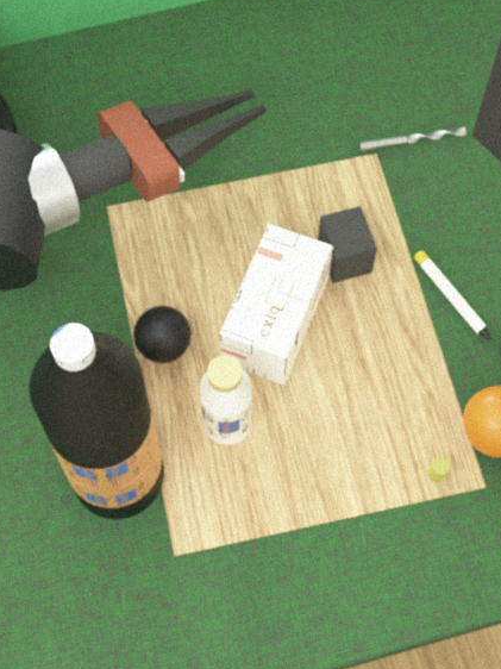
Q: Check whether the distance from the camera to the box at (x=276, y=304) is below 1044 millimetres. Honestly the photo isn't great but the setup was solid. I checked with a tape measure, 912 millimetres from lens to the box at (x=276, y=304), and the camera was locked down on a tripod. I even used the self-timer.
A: yes
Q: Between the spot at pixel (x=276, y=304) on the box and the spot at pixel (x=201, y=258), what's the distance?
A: 112 millimetres
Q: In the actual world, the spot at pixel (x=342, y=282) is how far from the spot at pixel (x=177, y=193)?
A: 170 millimetres
